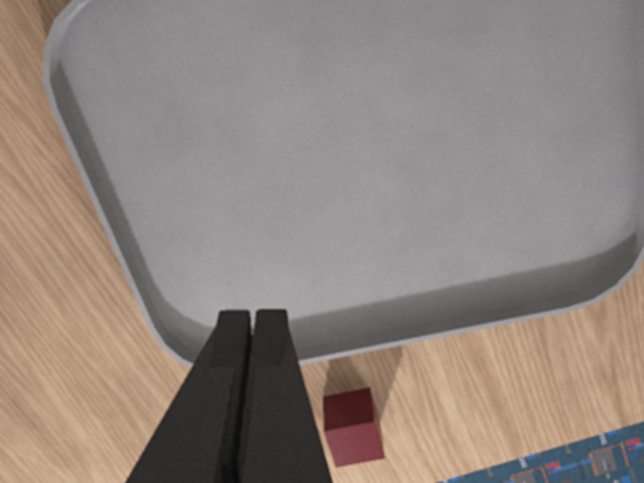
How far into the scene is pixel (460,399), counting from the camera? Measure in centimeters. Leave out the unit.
37.5
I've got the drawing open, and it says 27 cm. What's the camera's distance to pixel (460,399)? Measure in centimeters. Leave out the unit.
27
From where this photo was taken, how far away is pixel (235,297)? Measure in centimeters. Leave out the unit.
24.2
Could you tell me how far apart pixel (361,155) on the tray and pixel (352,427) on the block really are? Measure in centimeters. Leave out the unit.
11.1
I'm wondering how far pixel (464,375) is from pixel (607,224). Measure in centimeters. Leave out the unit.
8.6
